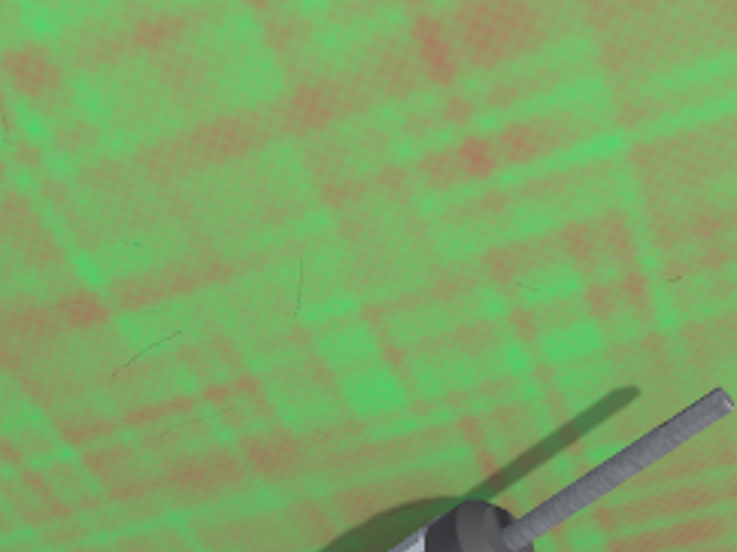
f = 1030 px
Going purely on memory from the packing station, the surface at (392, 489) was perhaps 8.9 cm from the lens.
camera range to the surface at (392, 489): 16.9 cm
